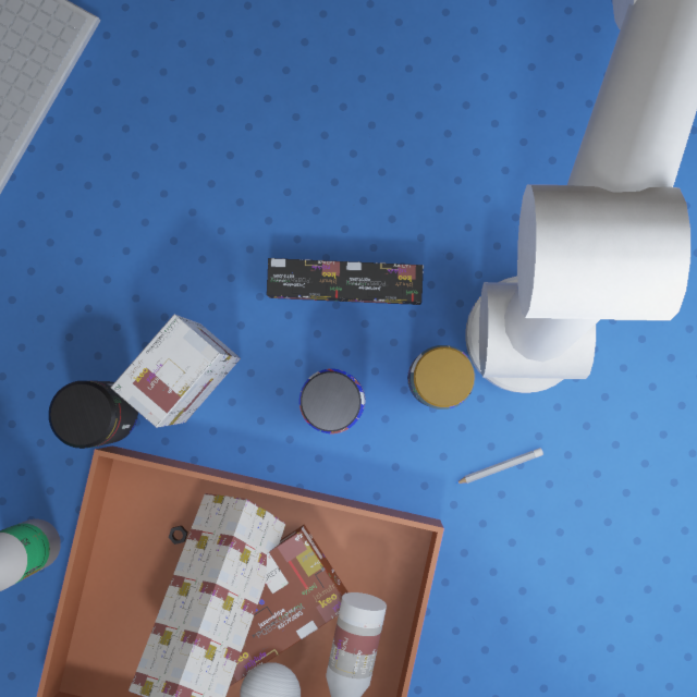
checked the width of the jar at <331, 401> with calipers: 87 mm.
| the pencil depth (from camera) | 1521 mm |
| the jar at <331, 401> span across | 87 mm |
